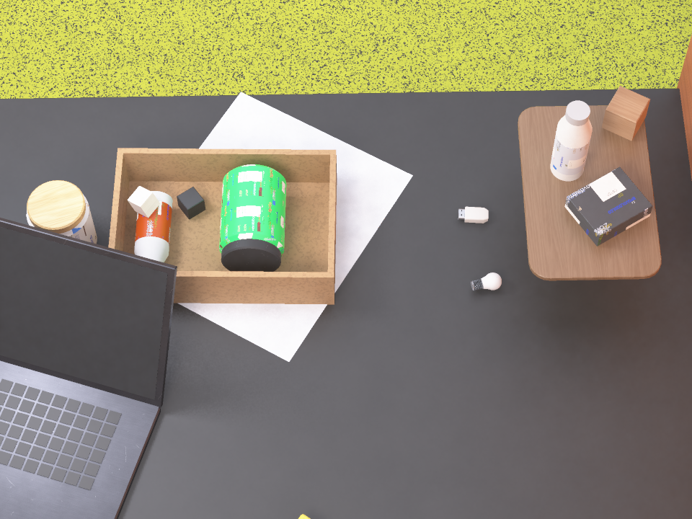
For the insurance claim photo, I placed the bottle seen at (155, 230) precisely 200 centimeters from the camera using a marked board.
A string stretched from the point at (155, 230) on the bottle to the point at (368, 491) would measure 40 centimeters.
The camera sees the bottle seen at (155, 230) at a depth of 200 centimeters.
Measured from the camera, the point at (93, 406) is 192 centimeters away.
